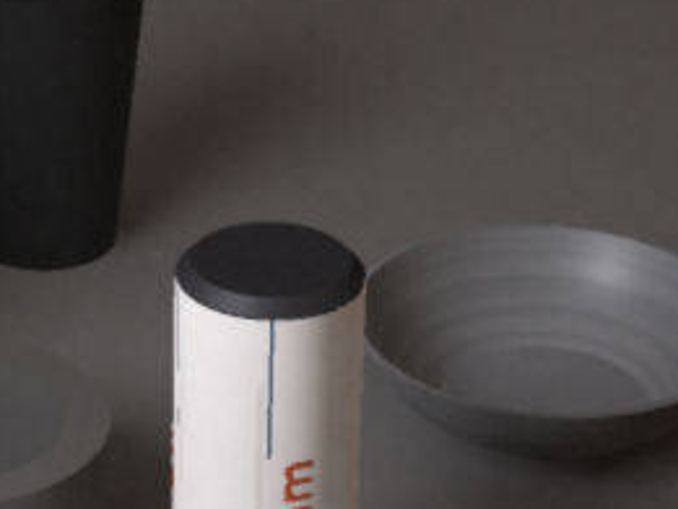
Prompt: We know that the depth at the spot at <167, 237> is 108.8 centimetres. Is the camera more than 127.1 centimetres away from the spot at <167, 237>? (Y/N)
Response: N.

